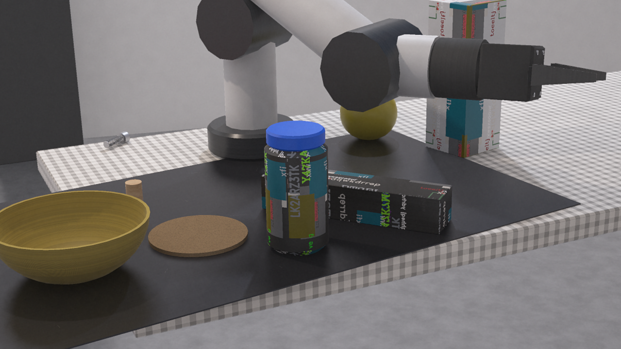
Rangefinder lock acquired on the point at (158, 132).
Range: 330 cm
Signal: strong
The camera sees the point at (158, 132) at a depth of 330 cm.
